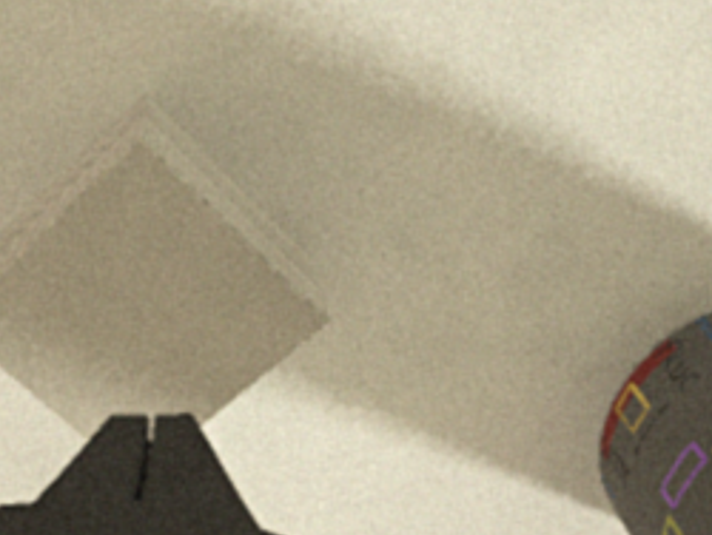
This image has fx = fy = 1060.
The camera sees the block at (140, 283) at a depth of 141 millimeters.
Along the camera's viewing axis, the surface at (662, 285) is 179 millimeters out.
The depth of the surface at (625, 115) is 166 millimeters.
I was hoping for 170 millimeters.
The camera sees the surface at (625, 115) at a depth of 166 millimeters.
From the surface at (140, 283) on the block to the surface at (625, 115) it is 78 millimeters.
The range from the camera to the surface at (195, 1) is 150 millimeters.
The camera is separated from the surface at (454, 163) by 165 millimeters.
